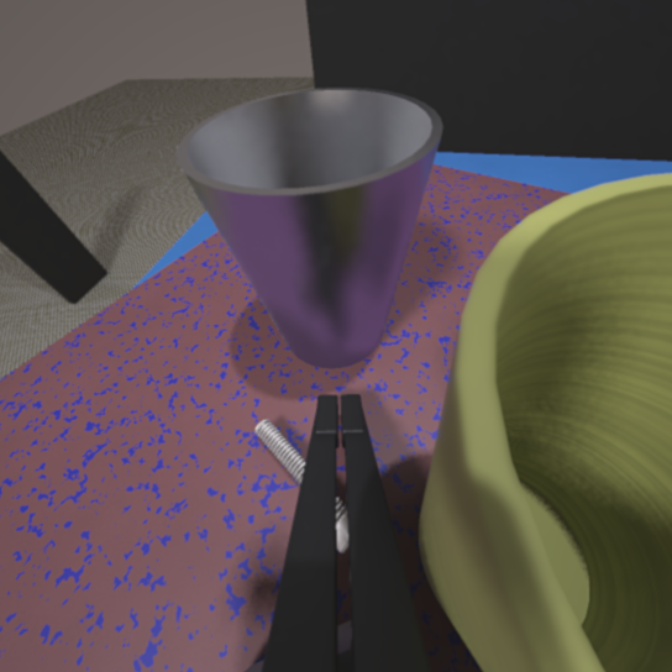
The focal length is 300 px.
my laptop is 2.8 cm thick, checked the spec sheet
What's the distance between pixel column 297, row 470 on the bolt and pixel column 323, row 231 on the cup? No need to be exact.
9 cm

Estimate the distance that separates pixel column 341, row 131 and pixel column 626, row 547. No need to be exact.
17 cm

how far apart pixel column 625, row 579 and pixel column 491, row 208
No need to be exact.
22 cm

